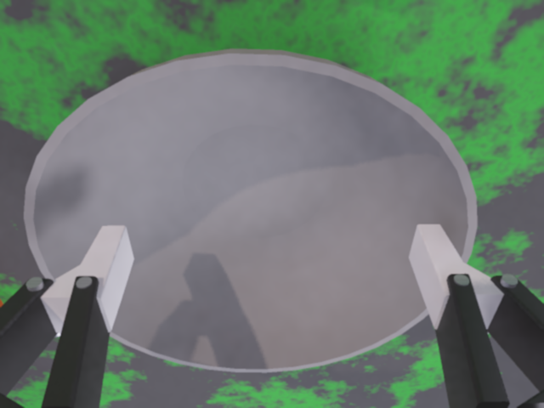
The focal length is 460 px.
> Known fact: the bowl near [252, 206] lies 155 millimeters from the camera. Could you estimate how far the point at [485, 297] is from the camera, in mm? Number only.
107
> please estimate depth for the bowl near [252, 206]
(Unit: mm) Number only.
155
